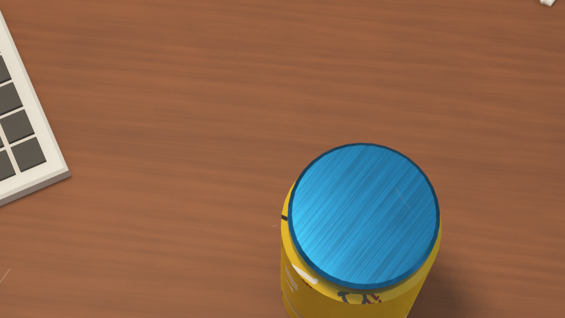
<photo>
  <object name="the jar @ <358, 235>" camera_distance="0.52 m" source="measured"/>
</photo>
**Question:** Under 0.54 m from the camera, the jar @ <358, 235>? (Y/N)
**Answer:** Y

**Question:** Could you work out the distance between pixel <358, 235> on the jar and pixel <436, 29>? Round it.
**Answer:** 0.22 m

